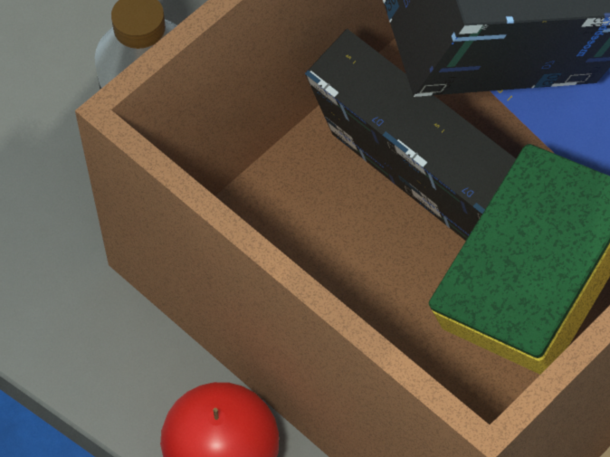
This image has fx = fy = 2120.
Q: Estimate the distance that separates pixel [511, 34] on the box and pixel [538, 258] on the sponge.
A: 12.1 cm.
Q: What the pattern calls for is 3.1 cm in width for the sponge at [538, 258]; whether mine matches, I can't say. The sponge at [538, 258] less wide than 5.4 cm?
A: No.
